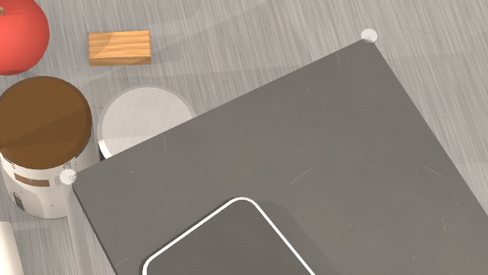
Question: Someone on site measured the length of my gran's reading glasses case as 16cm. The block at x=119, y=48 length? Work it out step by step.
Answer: Depth ≈ 109.7 cm
Opposite edges: (88, 49), (149, 47)
Span in pixels = sqrt((149 - 88)^2 + (49 - 47)^2) = 61 px
Focal length ≈ 1340 px
True span = depth * span in pixels / focal length = 109.7 * 61 / 1340 = 5.0 cm
